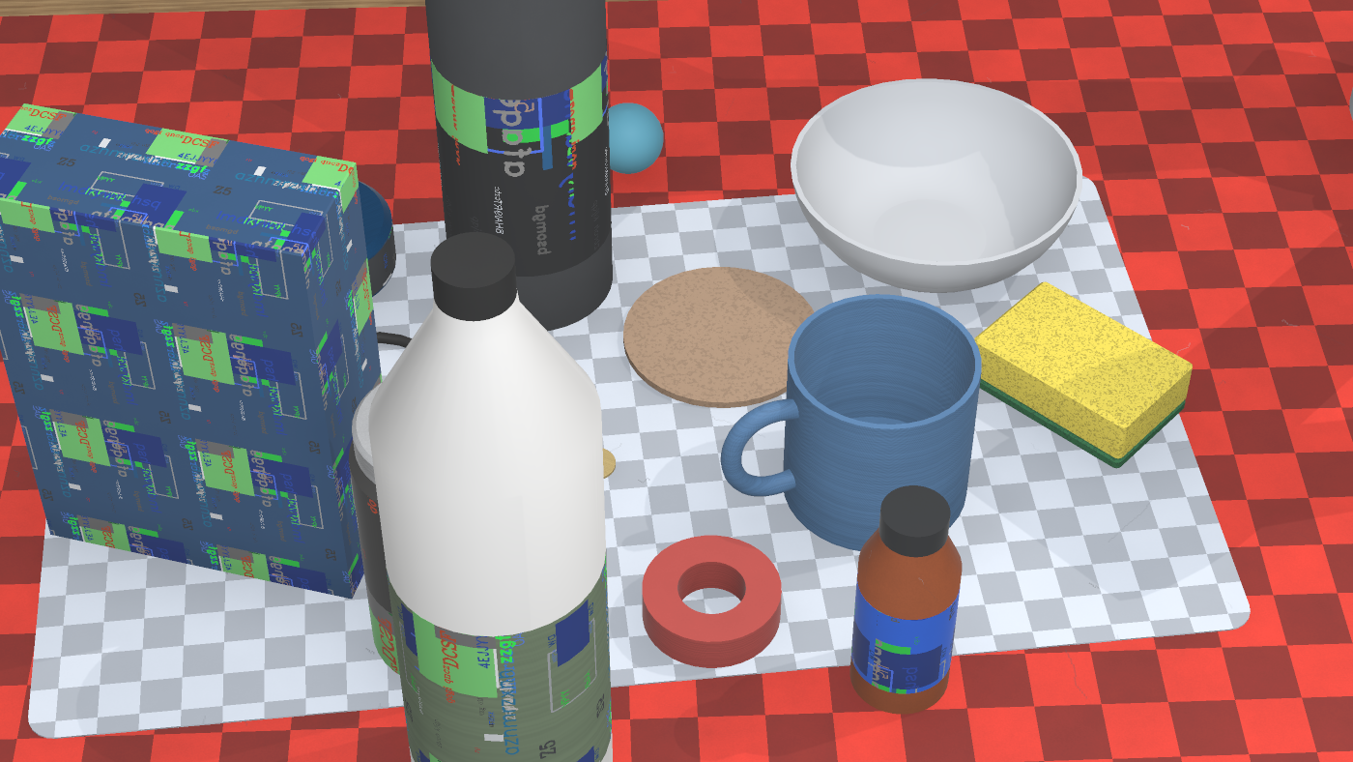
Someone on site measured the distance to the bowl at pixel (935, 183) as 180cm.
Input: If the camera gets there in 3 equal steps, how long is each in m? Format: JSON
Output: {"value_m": 0.6}
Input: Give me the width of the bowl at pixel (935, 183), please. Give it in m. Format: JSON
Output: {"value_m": 0.202}
